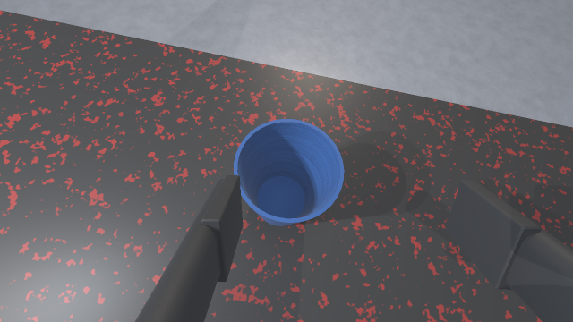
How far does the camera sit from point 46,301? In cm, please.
Approx. 25.1 cm.
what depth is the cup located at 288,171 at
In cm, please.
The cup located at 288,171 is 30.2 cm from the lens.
30.2 cm.
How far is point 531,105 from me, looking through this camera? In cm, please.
Approx. 118.8 cm.
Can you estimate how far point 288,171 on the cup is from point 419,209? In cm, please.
Approx. 16.8 cm.
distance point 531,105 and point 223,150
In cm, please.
Approx. 149.4 cm.
